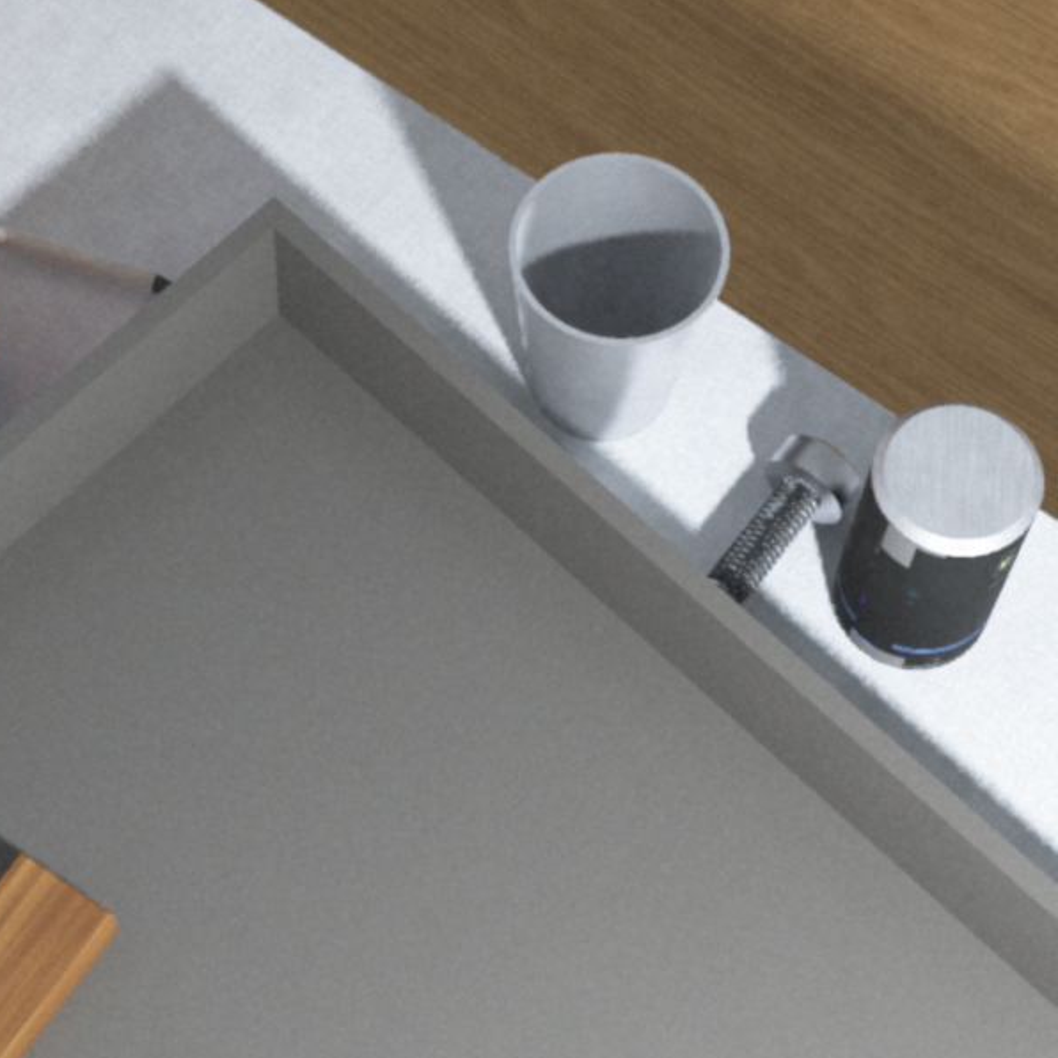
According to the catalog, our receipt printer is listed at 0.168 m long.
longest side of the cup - 0.12 m
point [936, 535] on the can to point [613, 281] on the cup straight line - 0.218 m
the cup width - 0.084 m
